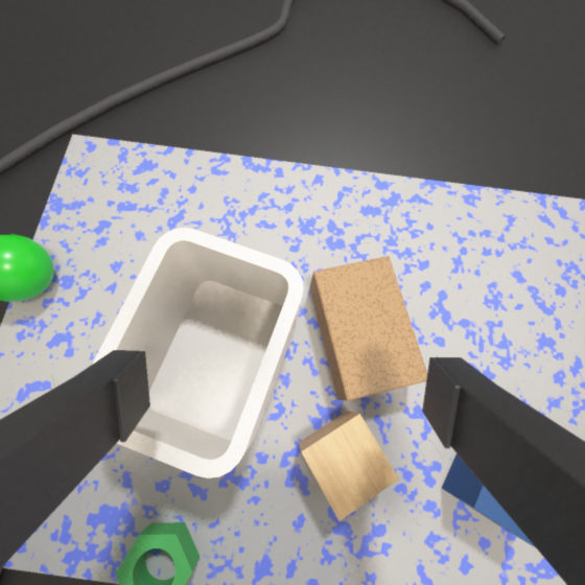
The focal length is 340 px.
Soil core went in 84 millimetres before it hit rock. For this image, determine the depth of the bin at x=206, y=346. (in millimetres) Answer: ~213 millimetres.
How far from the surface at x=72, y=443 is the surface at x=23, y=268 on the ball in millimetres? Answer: ~159 millimetres.
